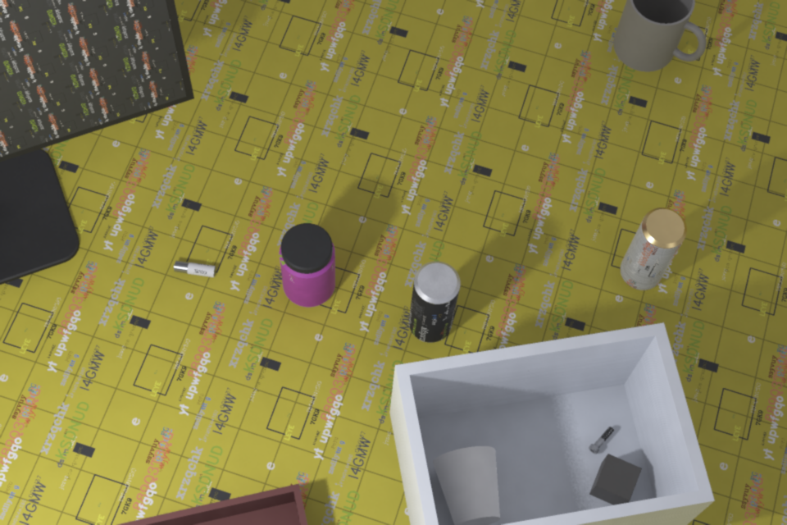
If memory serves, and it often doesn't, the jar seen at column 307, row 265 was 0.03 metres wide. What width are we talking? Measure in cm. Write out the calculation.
Distance ≈ 146.8 cm
Opposite edges: (280, 264), (334, 264)
Size in pixels = 334 − 280 = 54 px
Focal length ≈ 1250 px
Physical size = distance × size in pixels / focal length = 146.8 × 54 / 1250 = 6.3 cm
